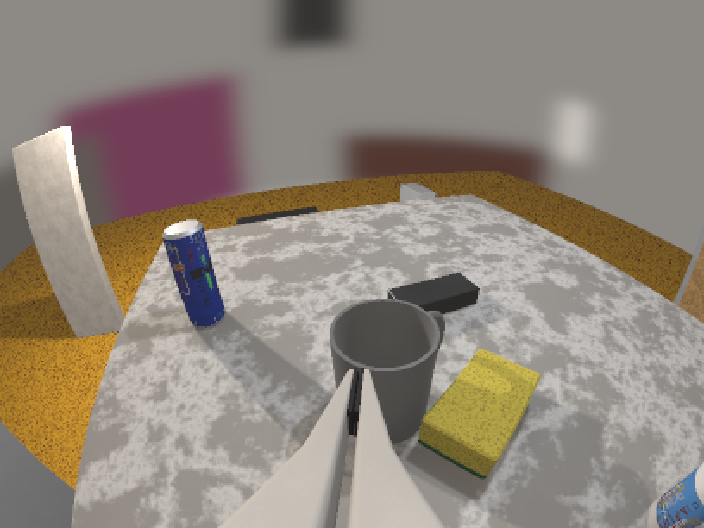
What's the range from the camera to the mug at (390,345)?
The depth of the mug at (390,345) is 274 millimetres.
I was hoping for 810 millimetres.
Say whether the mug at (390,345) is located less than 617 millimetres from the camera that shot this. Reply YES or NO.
YES
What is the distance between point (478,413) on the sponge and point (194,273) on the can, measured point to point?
A straight line from point (478,413) on the sponge to point (194,273) on the can would be 330 millimetres long.
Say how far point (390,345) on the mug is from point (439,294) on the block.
A straight line from point (390,345) on the mug to point (439,294) on the block would be 136 millimetres long.
